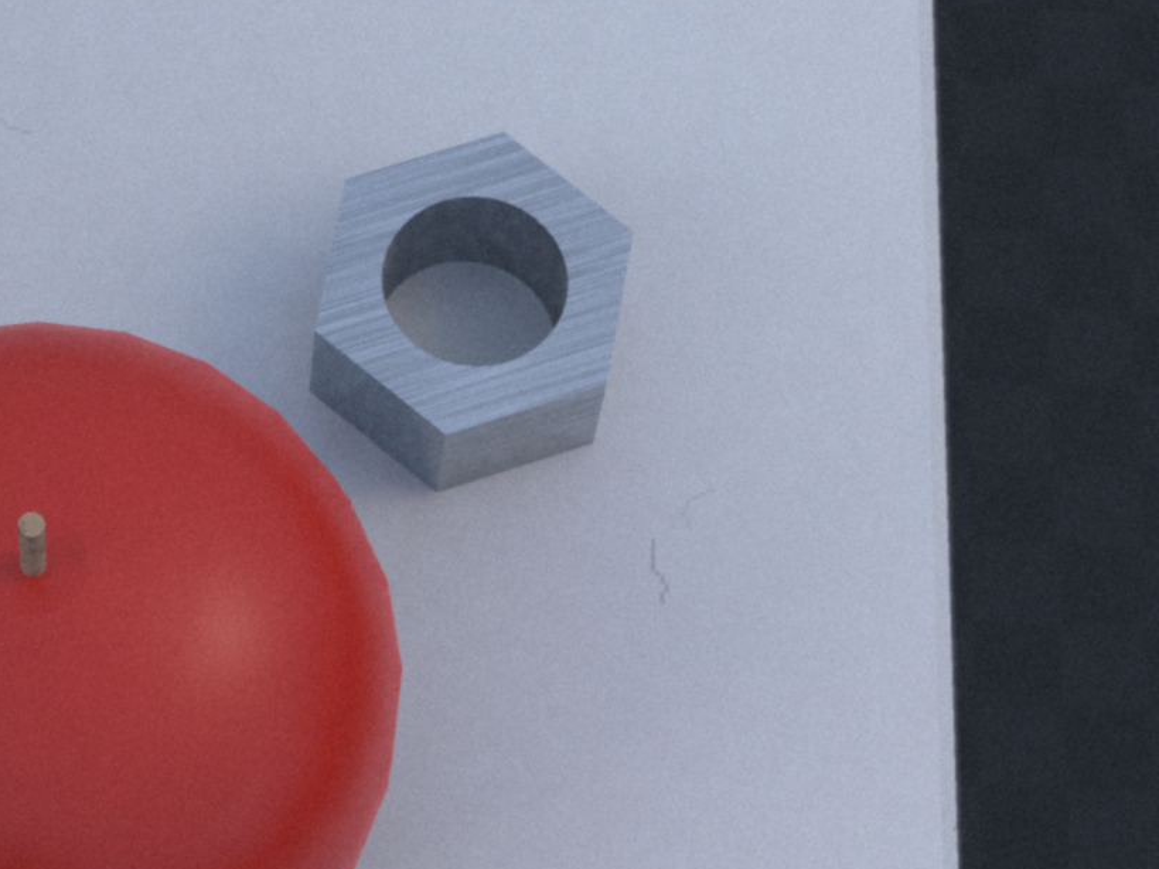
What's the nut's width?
about 32 mm
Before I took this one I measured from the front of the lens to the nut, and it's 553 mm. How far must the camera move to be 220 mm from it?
333 mm
